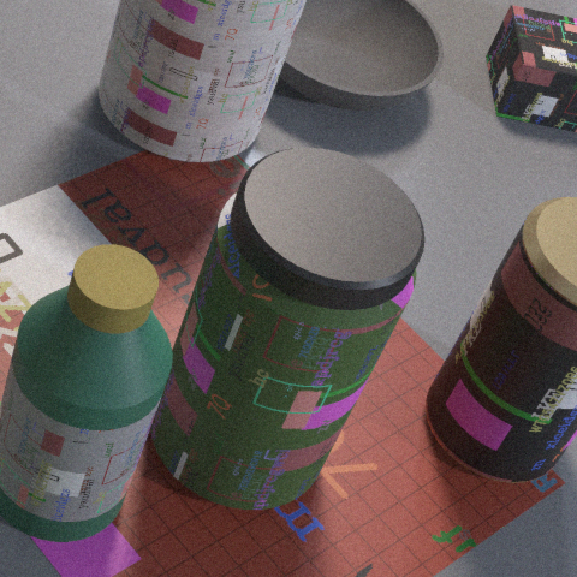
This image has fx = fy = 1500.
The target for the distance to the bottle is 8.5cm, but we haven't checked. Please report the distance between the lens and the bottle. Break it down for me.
True size: about 5.5 cm
Opposite edges: (10, 368), (154, 416)
Apparent size = sqrt((154 - 10)^2 + (416 - 368)^2) = 152 px
Depth = focal length * true size / apparent size = 1500 * 5.5 / 152 = 54.3 cm
